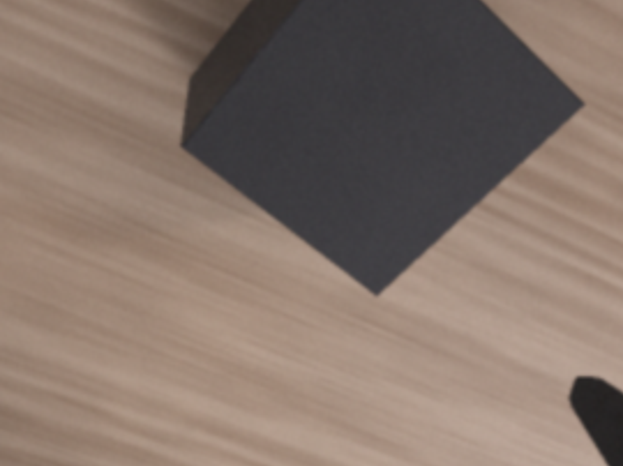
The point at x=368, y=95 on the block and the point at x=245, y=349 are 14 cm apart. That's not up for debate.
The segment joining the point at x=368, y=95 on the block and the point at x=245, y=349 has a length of 14 cm.
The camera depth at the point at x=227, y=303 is 28 cm.
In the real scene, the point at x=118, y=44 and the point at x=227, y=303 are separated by 10 cm, point to point.
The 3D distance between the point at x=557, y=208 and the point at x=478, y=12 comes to 12 cm.
